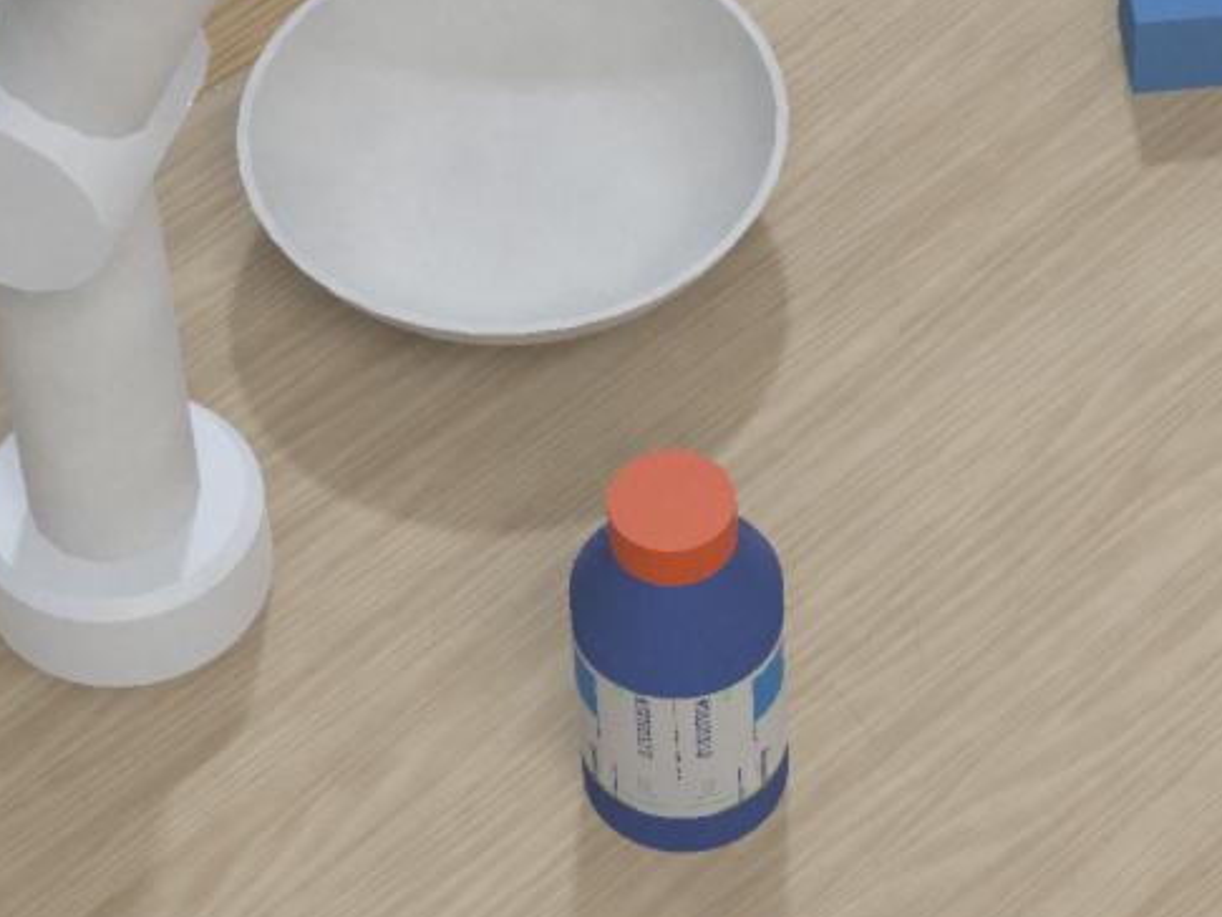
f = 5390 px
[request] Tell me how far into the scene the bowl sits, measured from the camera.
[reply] Approx. 146 centimeters
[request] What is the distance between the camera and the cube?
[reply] Approx. 145 centimeters
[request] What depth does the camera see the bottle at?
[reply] Approx. 126 centimeters
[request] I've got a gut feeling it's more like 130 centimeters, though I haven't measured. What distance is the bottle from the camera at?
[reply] Approx. 126 centimeters
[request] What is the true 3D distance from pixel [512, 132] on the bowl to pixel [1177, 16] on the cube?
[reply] Approx. 18 centimeters
